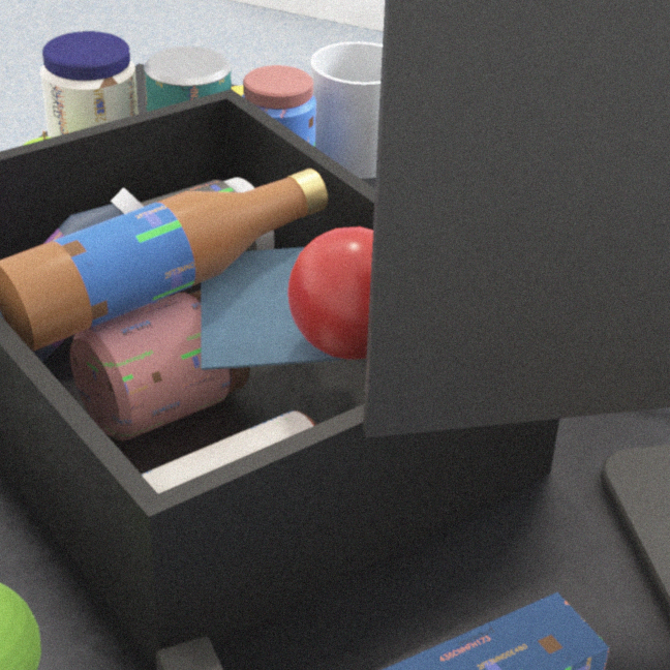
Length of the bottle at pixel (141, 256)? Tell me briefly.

Roughly 23.5 cm.

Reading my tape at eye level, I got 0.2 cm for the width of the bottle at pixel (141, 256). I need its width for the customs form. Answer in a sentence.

It looks closer to 5.8 cm, so I'd double-check that 0.2 cm.

